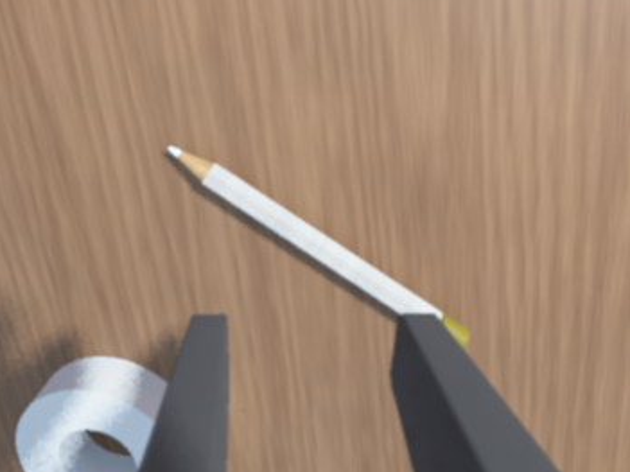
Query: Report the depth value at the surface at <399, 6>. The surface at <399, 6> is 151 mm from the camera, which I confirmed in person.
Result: 151 mm.
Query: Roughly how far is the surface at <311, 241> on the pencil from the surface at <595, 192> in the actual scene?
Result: 84 mm.
